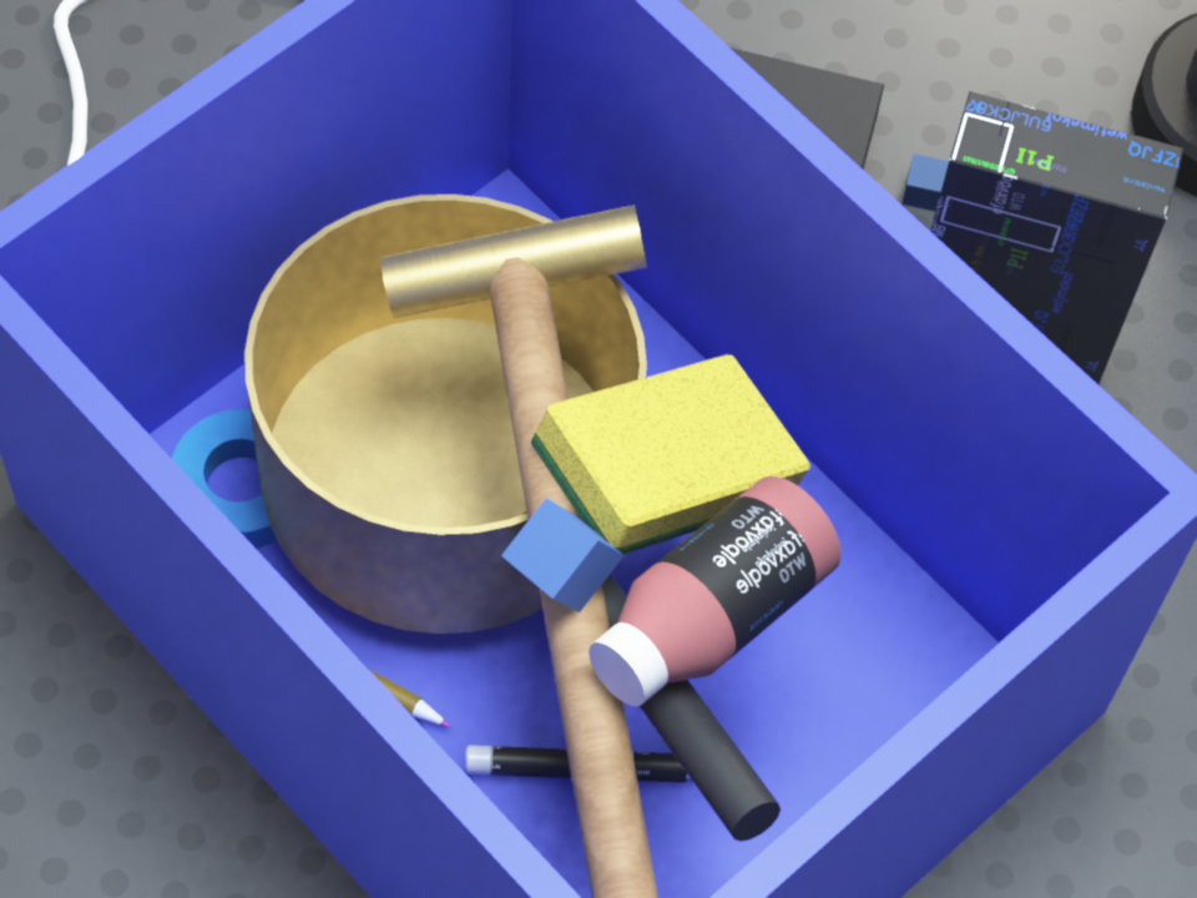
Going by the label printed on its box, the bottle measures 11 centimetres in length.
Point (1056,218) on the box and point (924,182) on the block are 17.6 centimetres apart.
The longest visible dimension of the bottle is 11 centimetres.
